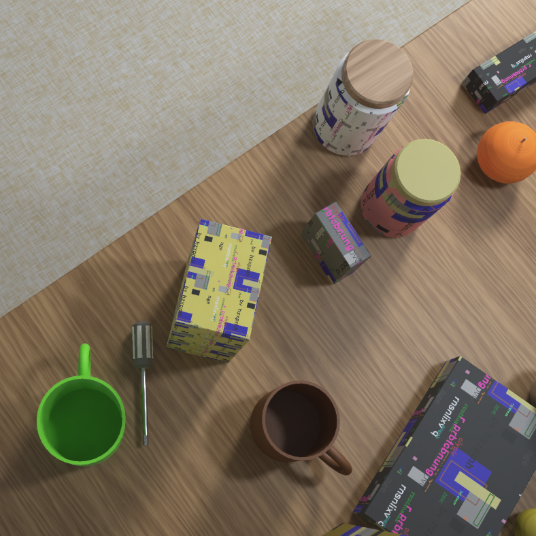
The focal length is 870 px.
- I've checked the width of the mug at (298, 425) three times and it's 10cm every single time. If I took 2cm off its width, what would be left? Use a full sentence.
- Going by the figure you gave, it's 8cm.
